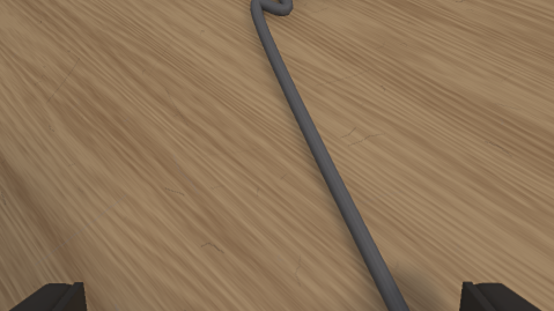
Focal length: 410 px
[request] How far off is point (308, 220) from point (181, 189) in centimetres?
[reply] about 4.6 cm
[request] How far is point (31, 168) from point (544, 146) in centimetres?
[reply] about 18.2 cm
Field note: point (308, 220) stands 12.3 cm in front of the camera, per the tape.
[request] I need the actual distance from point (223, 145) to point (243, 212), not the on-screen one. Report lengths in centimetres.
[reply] about 2.6 cm
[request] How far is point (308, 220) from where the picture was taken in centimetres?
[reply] 12.3 cm
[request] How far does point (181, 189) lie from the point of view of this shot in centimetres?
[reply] about 13.2 cm
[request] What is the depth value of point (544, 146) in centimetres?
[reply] about 12.9 cm
